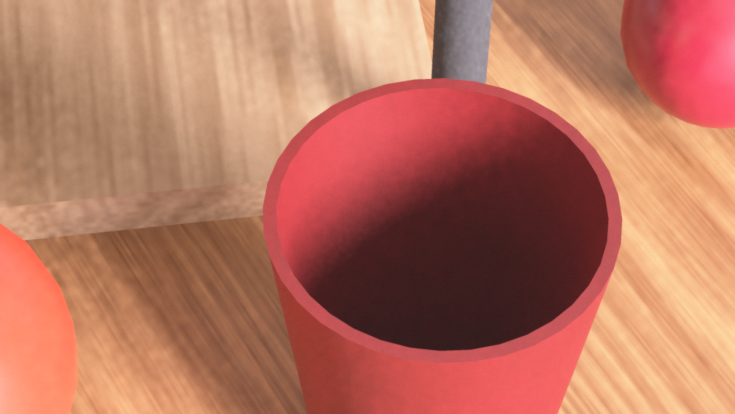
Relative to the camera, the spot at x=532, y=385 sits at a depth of 460 millimeters.
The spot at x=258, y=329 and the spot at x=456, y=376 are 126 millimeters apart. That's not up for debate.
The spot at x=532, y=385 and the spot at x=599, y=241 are 35 millimeters apart.
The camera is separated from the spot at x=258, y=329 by 550 millimeters.
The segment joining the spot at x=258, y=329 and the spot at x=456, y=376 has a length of 126 millimeters.
